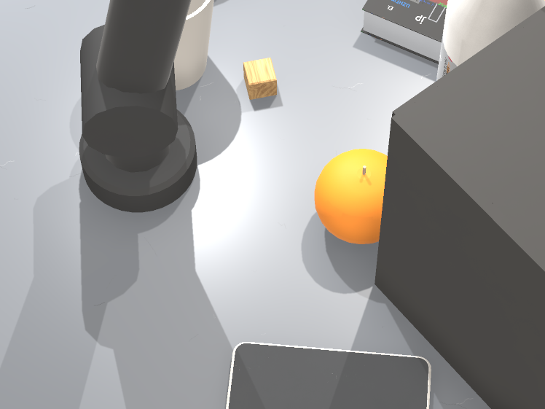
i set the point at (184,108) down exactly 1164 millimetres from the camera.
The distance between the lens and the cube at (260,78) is 1152 millimetres.
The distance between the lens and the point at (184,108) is 1164 millimetres.
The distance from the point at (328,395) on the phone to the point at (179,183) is 187 millimetres.
